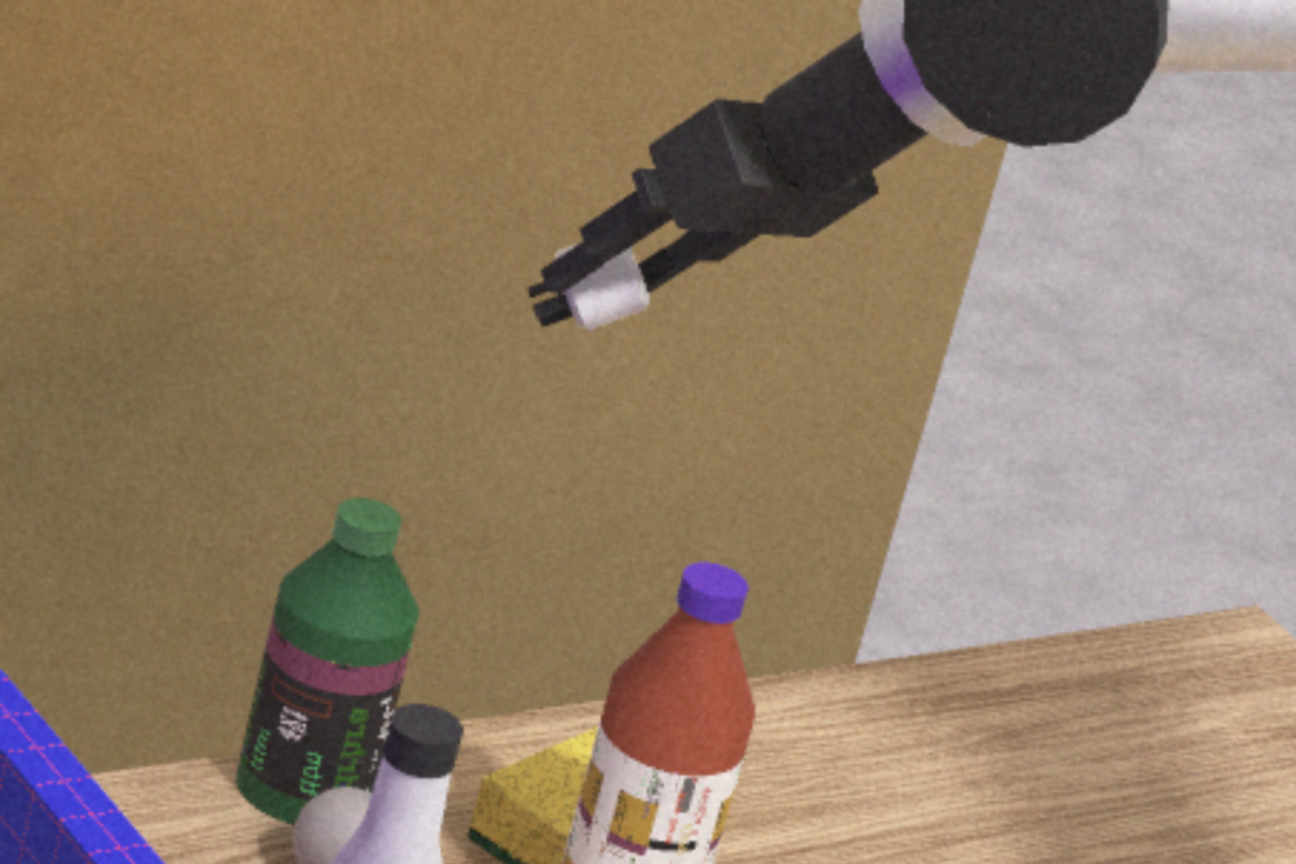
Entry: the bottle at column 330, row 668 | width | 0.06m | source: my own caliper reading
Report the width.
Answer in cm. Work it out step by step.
Actual size ≈ 6.0 cm (given)
No estimate is needed, so the answer is 6.0 cm.
